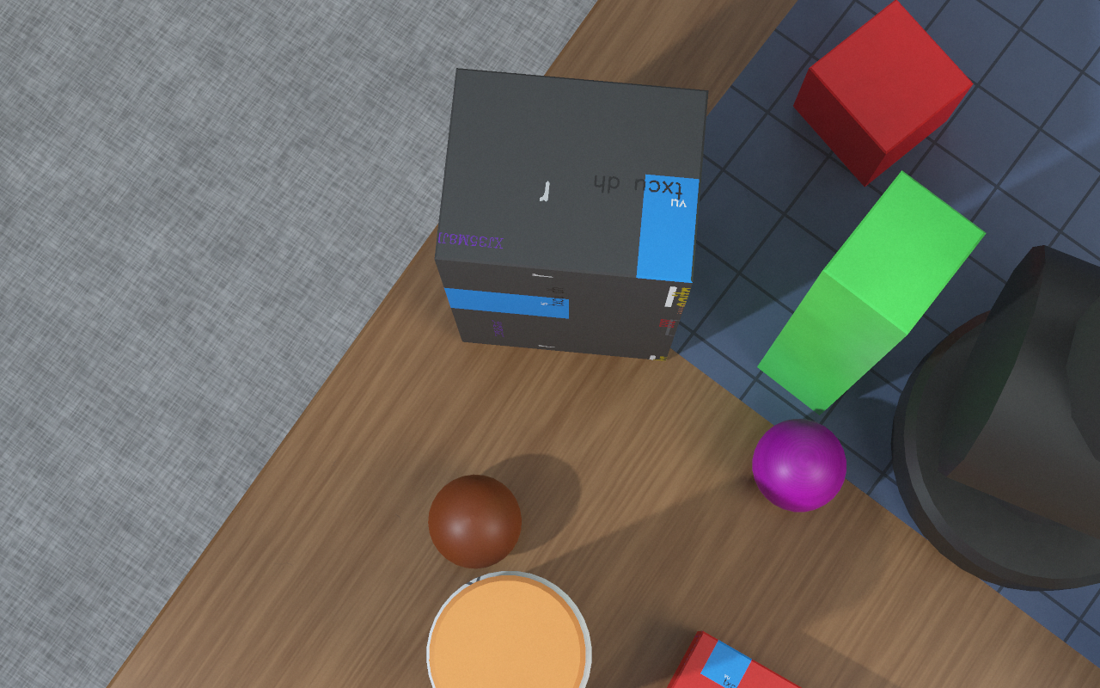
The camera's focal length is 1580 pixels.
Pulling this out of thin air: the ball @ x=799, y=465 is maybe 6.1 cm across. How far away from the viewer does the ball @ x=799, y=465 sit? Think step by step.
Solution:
Real size ≈ 3.9 cm
Edge pixels: (752, 465), (846, 465)
Apparent size = 846 - 752 = 94 px
Distance from the camera = focal length × real size / apparent size = 1580 × 3.9 / 94 = 65.6 cm
